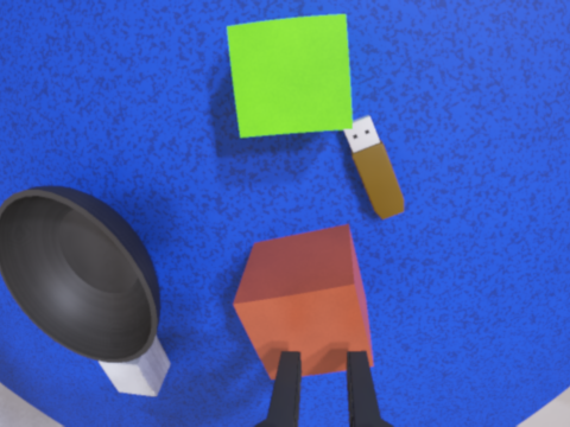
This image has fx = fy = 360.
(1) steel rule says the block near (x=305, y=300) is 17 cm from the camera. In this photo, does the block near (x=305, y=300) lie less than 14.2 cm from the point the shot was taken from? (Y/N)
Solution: N.
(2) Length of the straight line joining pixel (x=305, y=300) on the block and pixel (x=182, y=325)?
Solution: 14.5 cm.
